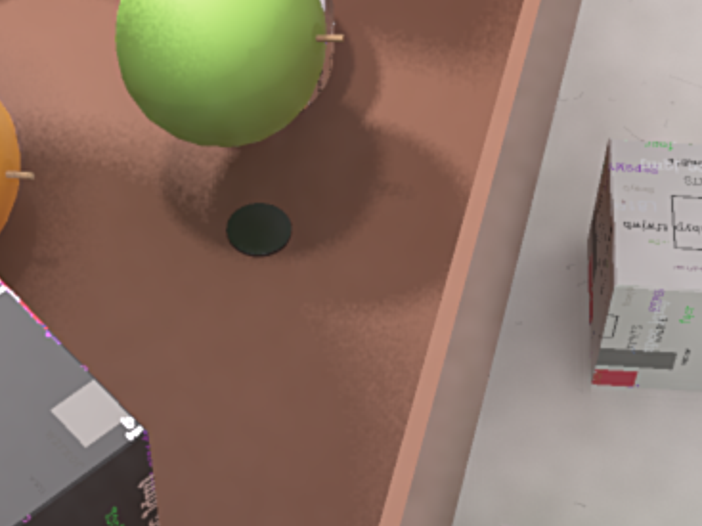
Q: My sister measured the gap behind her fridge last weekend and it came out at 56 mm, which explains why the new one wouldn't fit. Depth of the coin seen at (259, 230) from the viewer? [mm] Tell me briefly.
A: Roughly 704 mm.
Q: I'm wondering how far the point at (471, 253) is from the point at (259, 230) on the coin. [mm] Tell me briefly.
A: roughly 281 mm
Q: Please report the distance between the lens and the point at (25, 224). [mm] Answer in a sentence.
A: The camera is 705 mm from the point at (25, 224).
